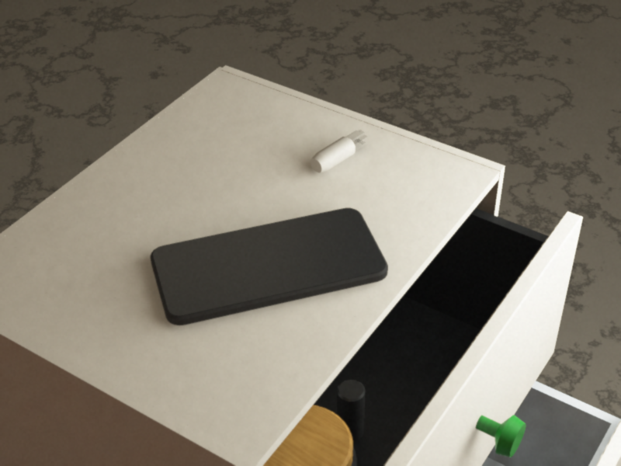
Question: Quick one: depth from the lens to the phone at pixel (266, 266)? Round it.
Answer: 67 cm.

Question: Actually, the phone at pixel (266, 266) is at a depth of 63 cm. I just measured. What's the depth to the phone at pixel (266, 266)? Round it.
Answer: 63 cm.

